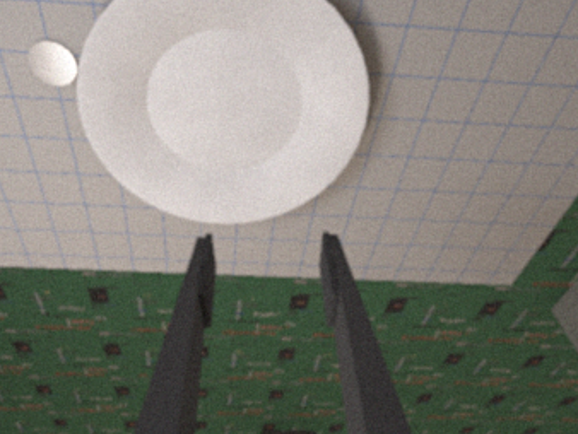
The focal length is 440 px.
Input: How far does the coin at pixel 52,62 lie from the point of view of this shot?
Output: roughly 231 mm
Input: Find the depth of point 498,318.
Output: roughly 1704 mm
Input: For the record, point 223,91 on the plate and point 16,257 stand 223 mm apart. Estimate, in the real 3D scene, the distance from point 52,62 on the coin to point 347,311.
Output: roughly 216 mm
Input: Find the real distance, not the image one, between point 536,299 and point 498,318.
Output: roughly 143 mm
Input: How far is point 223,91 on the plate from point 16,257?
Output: 223 mm
